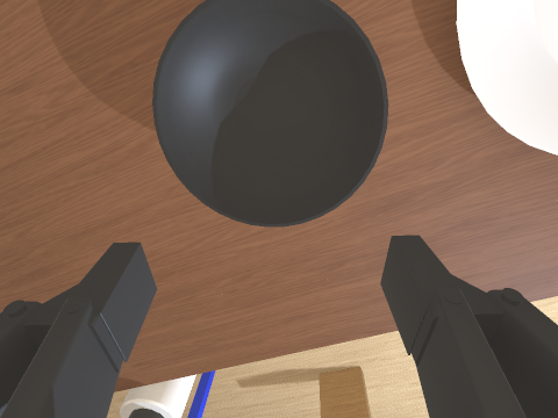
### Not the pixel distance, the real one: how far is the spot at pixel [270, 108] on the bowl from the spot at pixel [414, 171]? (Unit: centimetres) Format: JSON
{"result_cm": 14}

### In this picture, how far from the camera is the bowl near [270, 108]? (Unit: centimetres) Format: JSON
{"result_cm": 25.5}

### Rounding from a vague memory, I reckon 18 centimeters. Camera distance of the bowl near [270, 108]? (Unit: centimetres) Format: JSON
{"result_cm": 25.5}

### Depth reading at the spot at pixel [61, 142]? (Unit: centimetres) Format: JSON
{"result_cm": 28.9}

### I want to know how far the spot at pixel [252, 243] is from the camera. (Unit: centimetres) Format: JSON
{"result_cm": 32.1}

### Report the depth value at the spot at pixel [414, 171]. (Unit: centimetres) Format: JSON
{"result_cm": 27.3}

